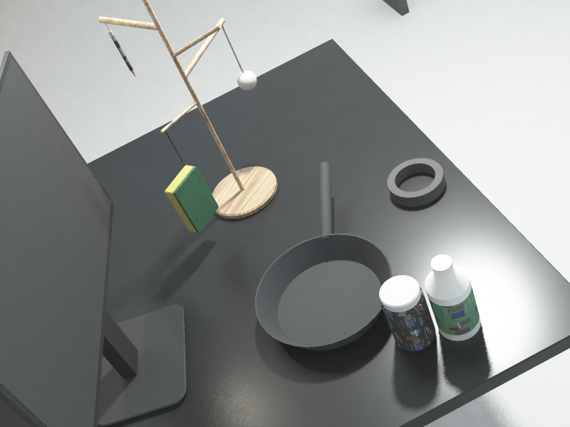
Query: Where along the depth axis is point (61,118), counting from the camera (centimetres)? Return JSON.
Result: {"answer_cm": 354}
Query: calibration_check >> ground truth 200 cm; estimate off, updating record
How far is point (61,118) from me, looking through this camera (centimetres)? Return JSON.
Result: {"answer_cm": 200}
